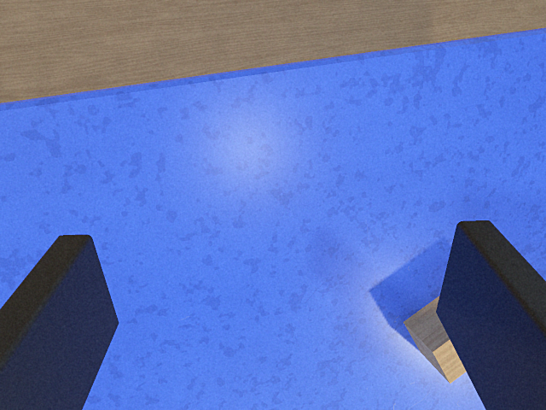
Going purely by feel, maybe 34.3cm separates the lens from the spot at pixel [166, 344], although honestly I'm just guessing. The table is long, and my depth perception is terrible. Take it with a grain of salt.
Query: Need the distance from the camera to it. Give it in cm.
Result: 20cm
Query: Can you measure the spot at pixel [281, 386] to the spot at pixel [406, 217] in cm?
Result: 12.1cm
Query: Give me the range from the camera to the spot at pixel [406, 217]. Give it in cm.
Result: 21.7cm
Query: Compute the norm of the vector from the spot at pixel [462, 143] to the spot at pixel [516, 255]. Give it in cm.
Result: 16.6cm
